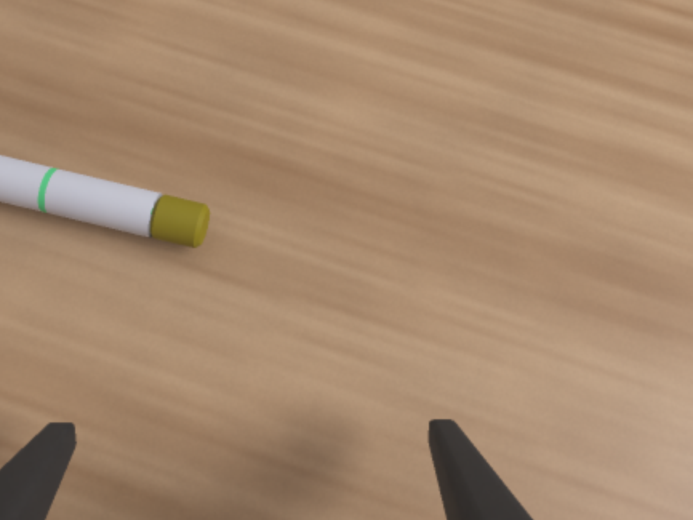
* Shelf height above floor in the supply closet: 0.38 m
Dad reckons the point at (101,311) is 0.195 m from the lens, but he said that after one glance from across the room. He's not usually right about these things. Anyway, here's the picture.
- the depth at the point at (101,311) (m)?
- Looks like 0.175 m.
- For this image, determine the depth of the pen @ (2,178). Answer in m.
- Maybe 0.172 m.
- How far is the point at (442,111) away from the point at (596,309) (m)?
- Roughly 0.062 m in a straight line.
